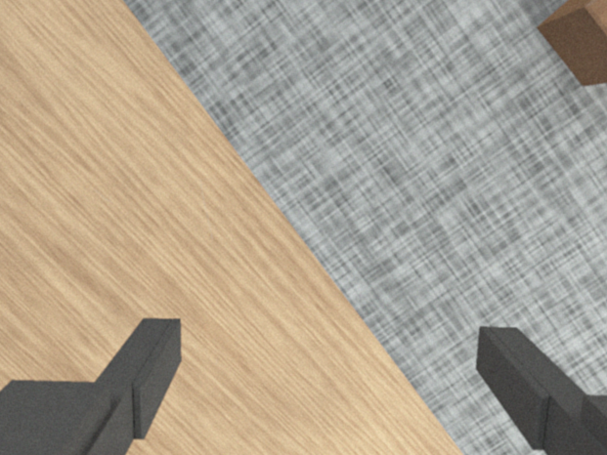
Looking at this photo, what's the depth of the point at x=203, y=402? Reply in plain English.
The distance between the lens and the point at x=203, y=402 is 32 cm.
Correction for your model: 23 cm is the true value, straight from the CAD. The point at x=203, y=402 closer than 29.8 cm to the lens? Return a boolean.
True
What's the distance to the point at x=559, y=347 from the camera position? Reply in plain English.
The point at x=559, y=347 is at a depth of 22.4 cm.
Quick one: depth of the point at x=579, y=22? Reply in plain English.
The z-distance from the camera to the point at x=579, y=22 is 17.6 cm.
